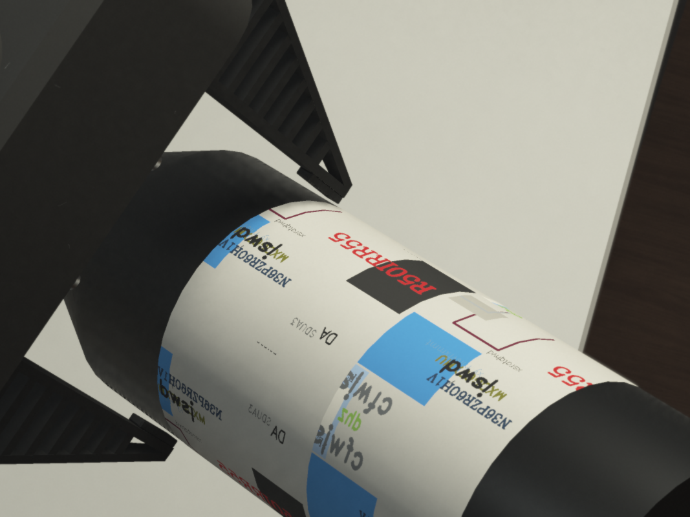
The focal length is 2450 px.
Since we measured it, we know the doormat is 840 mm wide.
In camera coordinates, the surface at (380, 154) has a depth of 976 mm.
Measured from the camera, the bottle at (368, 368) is 590 mm away.
